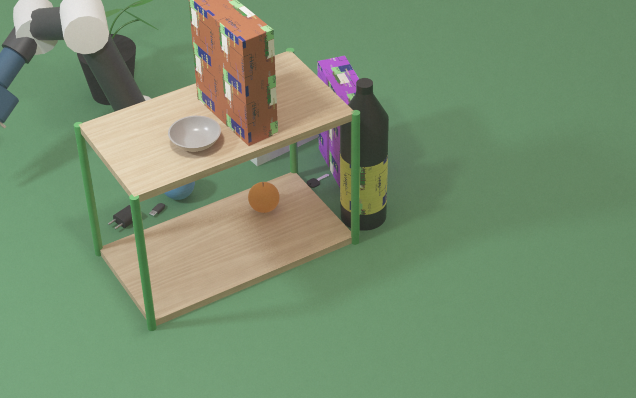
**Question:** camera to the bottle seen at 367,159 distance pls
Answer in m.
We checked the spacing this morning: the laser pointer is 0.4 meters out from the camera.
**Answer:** 2.43

